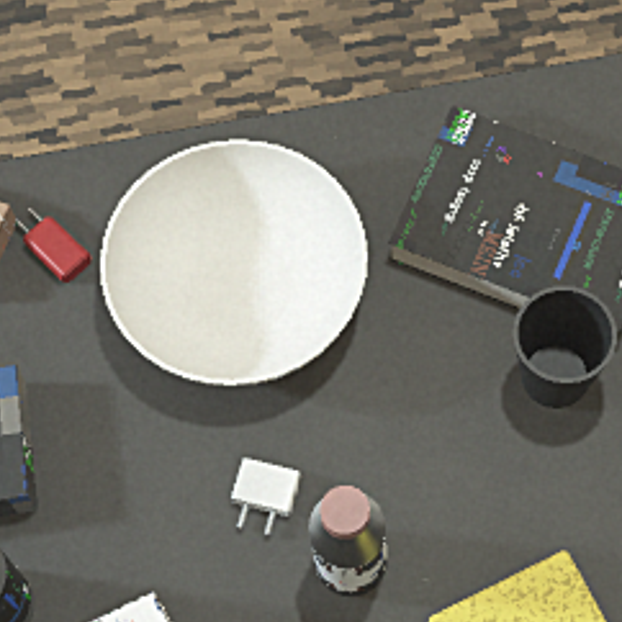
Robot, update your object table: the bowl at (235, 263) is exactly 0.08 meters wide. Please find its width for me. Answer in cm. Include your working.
Actual span = 8.0 cm (given)
Answer: 8.0 cm
